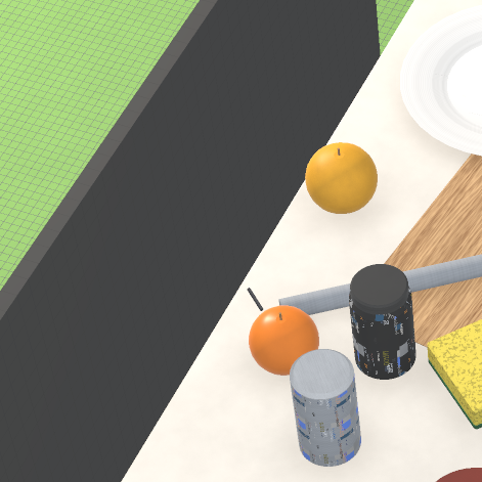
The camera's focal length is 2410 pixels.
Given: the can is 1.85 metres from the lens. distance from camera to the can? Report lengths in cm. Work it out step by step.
Depth = 185.0 cm (your figure)
There's nothing to calculate: the depth is 185.0 cm.
